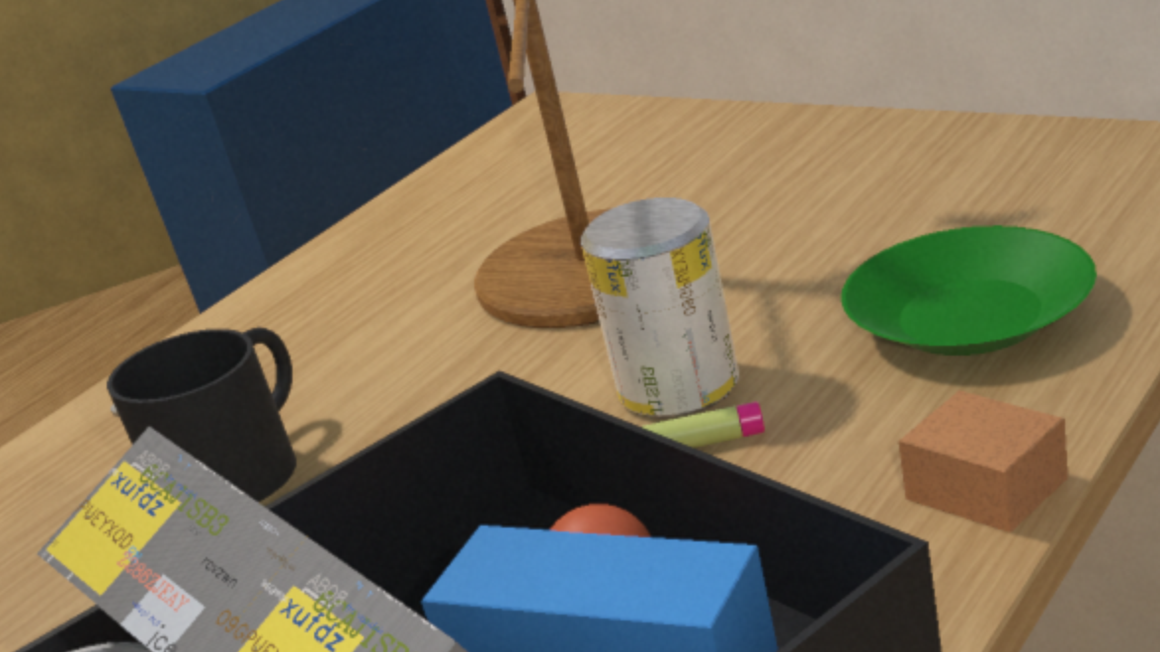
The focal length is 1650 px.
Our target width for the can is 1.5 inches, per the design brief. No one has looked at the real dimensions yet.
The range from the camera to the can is 36.3 inches.
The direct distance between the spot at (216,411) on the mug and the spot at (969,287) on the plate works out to 18 inches.
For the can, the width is 2.8 inches.
